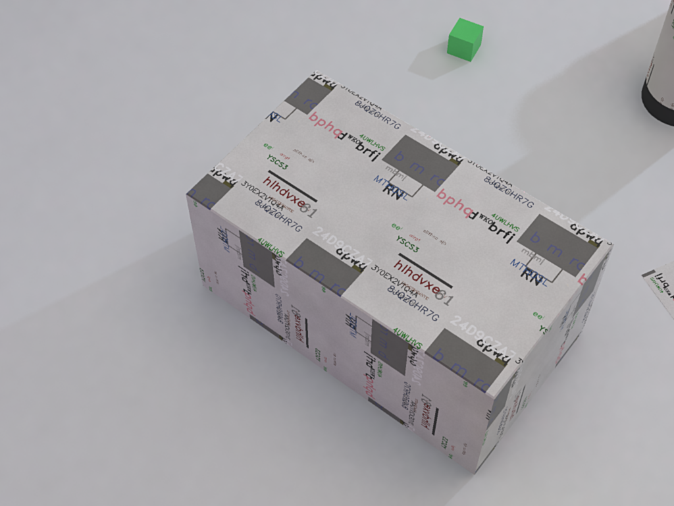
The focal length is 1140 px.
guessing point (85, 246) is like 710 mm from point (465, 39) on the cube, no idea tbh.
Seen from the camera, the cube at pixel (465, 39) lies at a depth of 759 mm.
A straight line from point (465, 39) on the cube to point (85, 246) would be 283 mm long.
